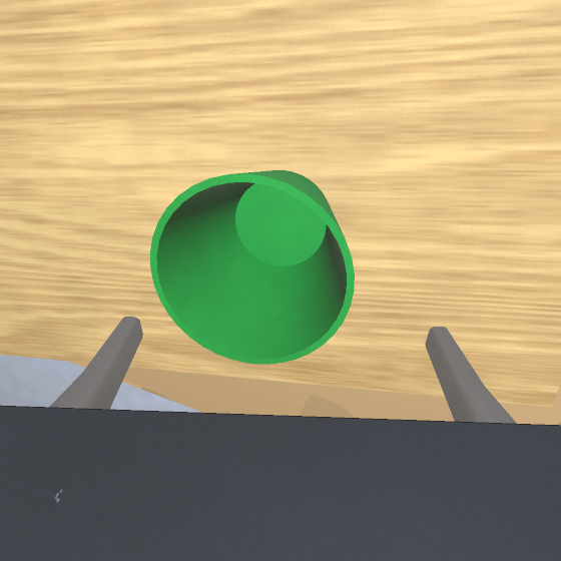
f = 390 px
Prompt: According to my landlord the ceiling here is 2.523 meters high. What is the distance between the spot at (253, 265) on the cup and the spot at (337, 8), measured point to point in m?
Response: 0.134 meters.

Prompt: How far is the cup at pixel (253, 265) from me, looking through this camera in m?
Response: 0.229 meters.

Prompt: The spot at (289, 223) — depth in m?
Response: 0.222 meters.

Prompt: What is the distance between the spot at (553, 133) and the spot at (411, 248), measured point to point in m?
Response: 0.084 meters.

